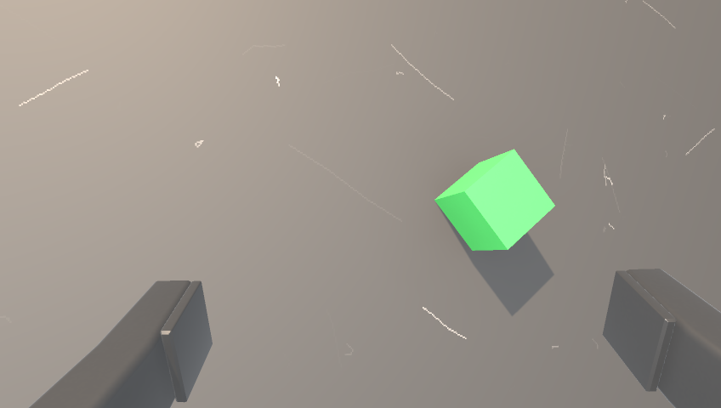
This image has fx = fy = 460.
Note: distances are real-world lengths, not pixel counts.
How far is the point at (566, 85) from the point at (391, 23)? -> roughly 88 mm
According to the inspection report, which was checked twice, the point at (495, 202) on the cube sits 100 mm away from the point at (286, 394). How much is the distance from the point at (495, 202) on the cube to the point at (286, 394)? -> 100 mm
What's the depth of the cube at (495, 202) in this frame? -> roughly 162 mm
